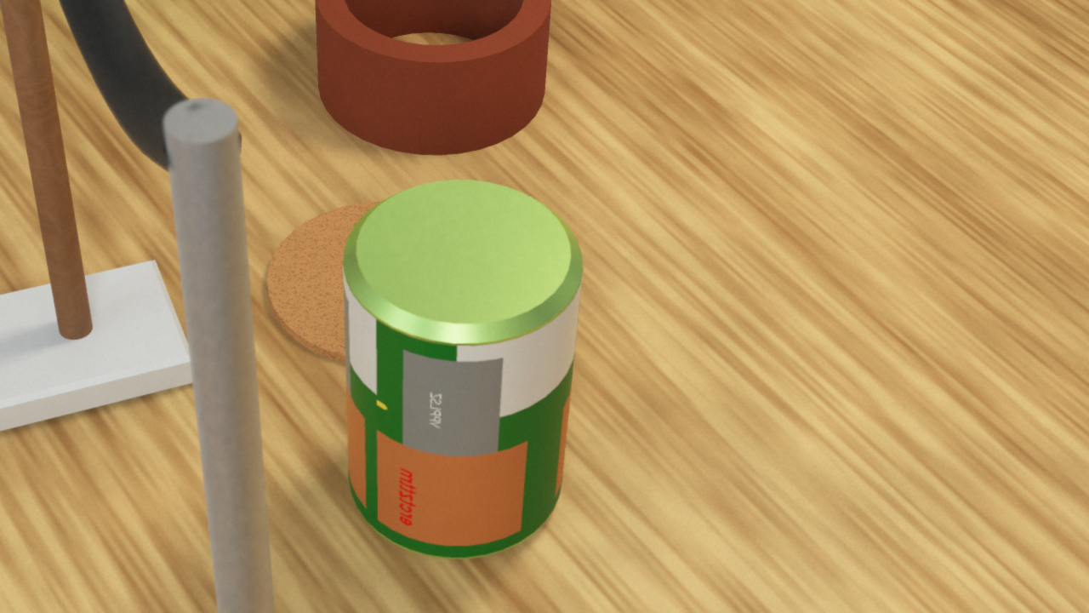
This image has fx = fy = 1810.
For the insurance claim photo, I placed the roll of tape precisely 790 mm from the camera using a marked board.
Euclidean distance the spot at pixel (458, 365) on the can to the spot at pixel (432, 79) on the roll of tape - 241 mm
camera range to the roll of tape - 790 mm
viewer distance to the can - 581 mm
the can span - 136 mm
